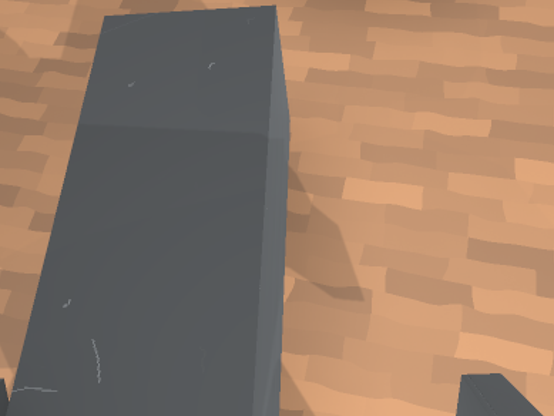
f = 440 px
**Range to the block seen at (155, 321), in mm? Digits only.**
102

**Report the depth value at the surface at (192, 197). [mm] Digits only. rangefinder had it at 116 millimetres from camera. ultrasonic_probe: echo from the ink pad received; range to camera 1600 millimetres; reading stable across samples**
116

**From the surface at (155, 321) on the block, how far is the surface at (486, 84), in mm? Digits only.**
166

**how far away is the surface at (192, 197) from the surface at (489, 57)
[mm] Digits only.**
153

